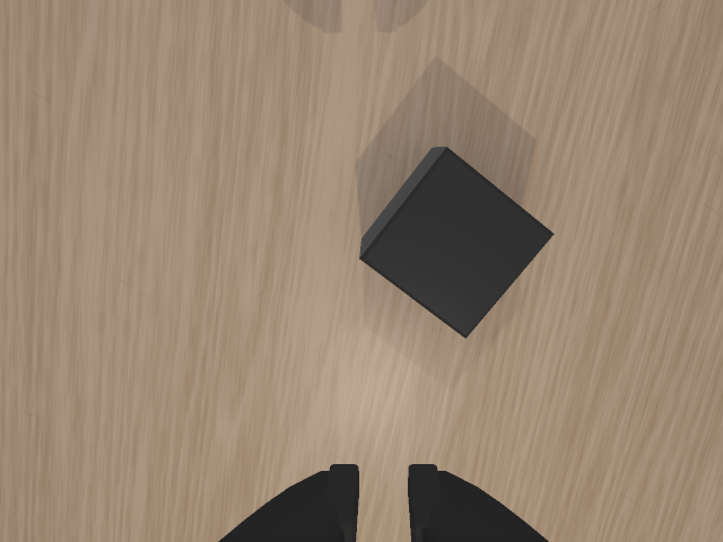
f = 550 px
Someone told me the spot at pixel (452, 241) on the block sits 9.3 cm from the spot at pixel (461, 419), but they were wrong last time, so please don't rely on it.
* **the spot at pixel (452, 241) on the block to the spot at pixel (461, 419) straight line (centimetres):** 12.1
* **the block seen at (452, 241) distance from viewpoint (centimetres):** 21.8
